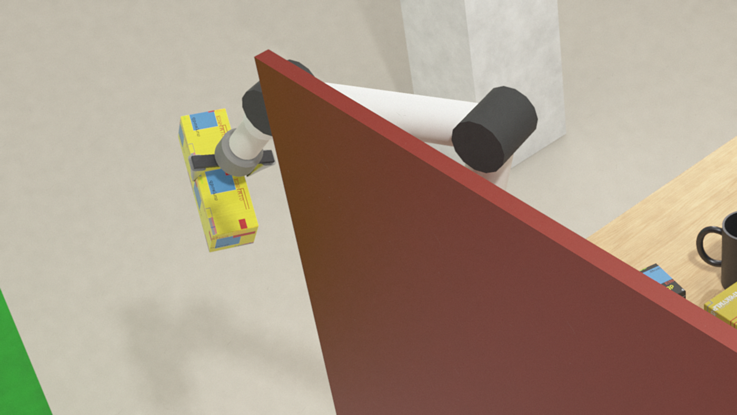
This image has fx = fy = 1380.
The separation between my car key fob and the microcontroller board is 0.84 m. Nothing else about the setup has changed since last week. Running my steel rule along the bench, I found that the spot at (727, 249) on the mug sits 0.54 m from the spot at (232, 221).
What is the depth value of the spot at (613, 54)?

3.05 m

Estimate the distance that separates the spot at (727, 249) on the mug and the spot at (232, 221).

0.54 m

